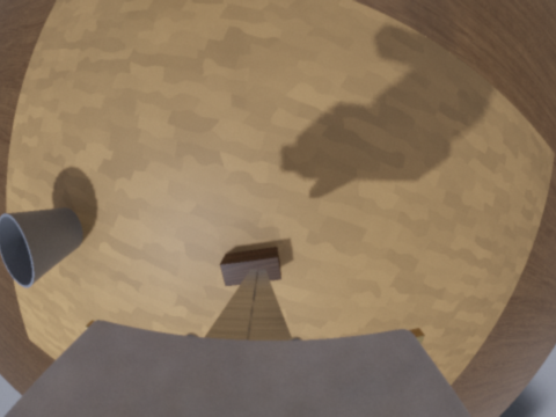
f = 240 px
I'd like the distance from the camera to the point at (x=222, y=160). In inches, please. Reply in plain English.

Along the camera's viewing axis, the point at (x=222, y=160) is 9.5 inches out.

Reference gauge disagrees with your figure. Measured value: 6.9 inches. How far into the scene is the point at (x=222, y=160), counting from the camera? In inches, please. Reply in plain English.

The distance from the camera to the point at (x=222, y=160) is 6.9 inches.

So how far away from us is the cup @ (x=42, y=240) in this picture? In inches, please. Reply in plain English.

The cup @ (x=42, y=240) sits 4.9 inches from the camera.

